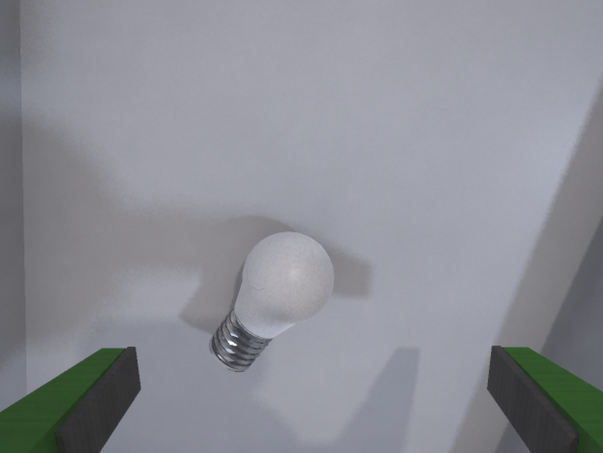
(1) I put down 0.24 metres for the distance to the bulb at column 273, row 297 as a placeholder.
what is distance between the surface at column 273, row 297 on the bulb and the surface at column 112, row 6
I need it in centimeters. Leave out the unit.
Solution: 9.9
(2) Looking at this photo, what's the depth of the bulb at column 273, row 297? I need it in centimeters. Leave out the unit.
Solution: 10.8
